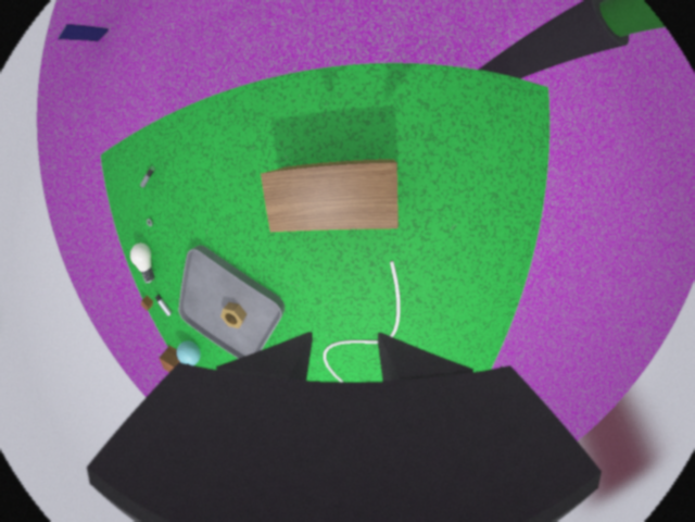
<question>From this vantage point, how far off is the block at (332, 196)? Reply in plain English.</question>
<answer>Its depth is about 217 mm.</answer>
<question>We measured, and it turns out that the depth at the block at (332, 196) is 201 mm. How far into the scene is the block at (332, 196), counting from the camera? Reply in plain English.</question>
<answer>201 mm, as you mentioned.</answer>
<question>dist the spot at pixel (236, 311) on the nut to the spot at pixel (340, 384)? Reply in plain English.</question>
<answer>It comes to 322 mm.</answer>
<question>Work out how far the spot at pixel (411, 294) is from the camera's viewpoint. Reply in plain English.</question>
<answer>It's 302 mm away.</answer>
